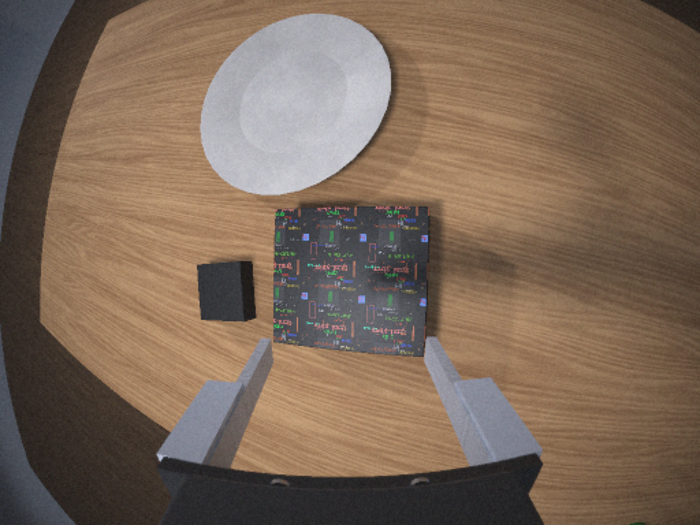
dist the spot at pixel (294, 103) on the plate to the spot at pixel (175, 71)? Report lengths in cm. Looks like 25.9 cm.
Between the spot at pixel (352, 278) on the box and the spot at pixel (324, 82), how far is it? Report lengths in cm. Approximately 23.3 cm.
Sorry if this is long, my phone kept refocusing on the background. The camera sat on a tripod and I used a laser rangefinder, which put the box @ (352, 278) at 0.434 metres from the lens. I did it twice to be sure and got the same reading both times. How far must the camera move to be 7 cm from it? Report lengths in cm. That comes to 36.4 cm.
